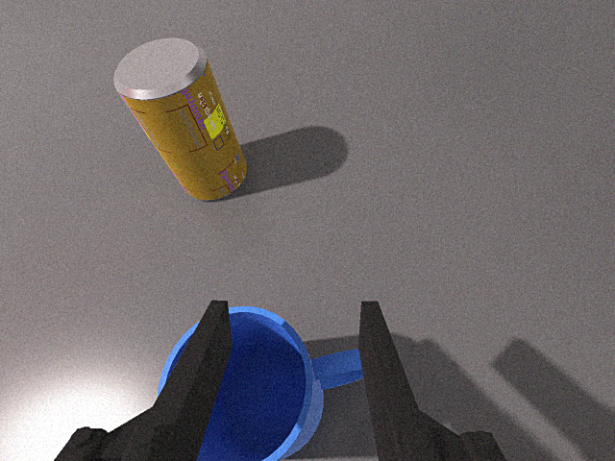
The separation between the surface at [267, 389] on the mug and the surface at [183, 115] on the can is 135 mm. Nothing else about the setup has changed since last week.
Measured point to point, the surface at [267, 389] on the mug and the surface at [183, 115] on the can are 135 mm apart.
